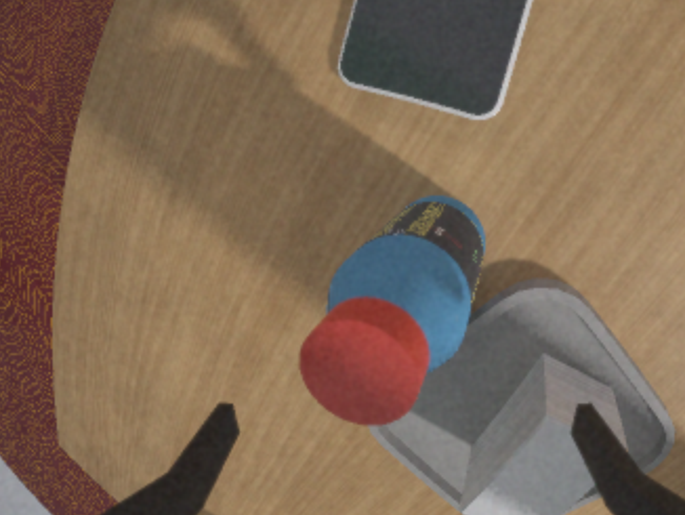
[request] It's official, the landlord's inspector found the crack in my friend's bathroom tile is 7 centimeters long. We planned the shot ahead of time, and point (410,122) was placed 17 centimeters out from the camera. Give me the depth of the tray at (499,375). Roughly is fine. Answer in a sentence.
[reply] In camera coordinates, the tray at (499,375) has a depth of 19 centimeters.
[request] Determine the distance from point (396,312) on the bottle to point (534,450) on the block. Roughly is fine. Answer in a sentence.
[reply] The segment joining point (396,312) on the bottle and point (534,450) on the block has a length of 10 centimeters.
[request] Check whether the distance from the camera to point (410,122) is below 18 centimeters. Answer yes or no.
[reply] Yes.
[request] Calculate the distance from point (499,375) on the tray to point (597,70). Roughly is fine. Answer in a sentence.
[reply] In the real scene, point (499,375) on the tray and point (597,70) are separated by 14 centimeters, point to point.
